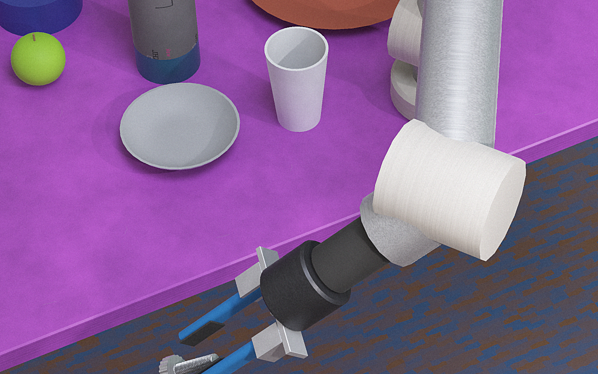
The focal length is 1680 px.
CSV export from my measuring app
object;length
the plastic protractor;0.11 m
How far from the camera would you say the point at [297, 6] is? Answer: Close to 2 m.
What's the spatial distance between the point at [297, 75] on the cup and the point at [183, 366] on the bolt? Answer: I get 0.4 m.
